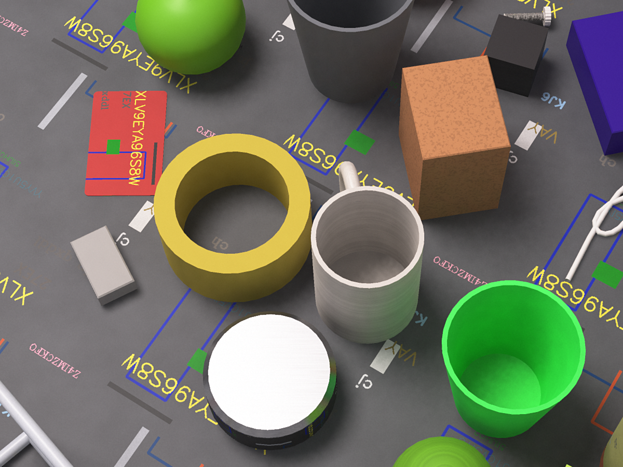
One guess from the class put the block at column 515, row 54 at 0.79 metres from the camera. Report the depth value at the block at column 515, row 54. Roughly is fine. 0.93 metres.
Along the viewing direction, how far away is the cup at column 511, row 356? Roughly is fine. 0.87 metres.
